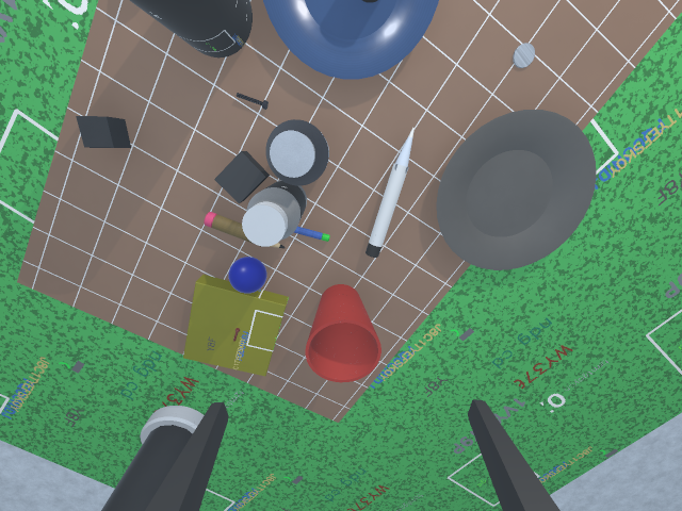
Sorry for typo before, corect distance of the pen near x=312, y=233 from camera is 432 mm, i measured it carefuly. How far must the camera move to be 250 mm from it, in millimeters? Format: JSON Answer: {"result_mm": 182}
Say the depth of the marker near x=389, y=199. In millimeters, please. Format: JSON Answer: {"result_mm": 407}
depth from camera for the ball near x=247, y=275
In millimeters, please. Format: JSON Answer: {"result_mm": 407}
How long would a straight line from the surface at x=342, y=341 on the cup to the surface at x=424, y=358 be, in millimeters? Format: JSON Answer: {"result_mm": 186}
